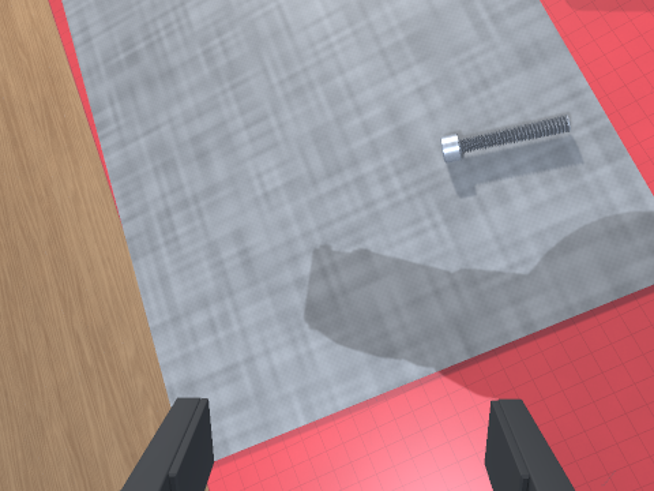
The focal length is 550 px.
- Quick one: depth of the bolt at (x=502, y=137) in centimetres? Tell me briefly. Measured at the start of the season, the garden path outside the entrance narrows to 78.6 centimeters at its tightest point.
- I'd say 24.4 cm.
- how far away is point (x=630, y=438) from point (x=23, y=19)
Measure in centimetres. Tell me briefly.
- That's roughly 179.6 cm.
